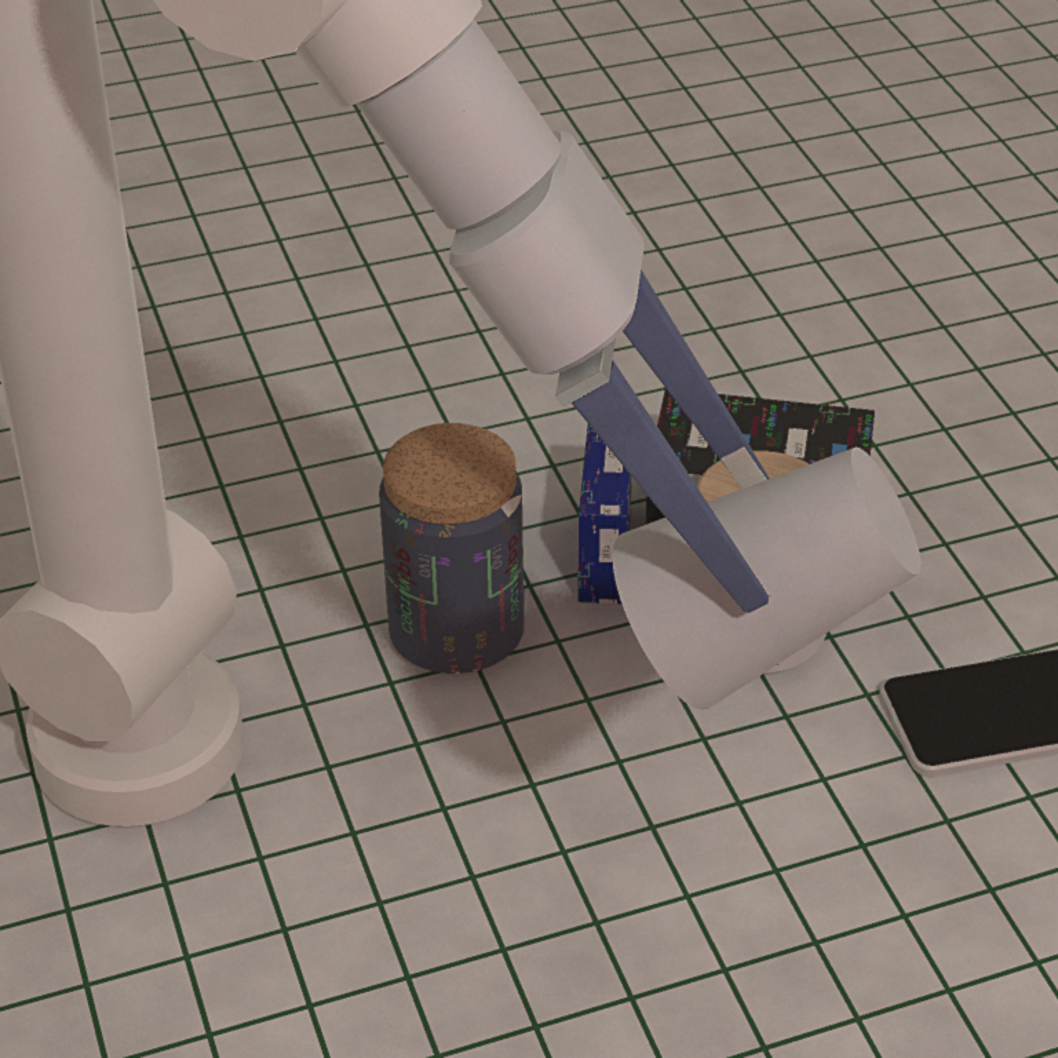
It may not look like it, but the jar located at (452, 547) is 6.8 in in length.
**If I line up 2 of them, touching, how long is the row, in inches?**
13.6 in

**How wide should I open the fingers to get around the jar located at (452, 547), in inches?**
3.7 in

